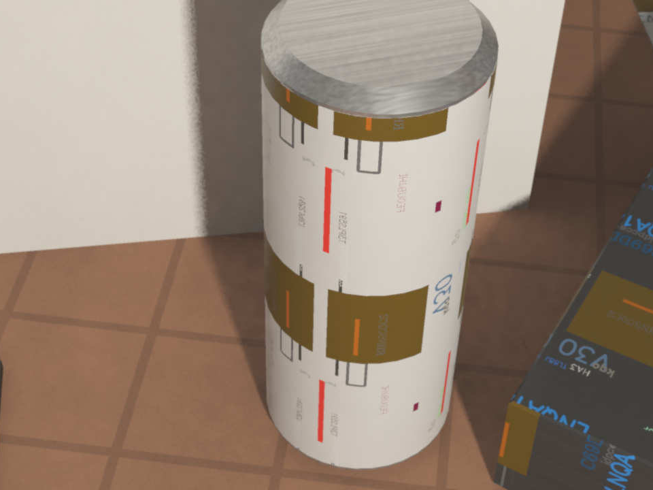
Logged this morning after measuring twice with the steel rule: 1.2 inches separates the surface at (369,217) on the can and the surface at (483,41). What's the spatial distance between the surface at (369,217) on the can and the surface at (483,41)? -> 1.2 inches.
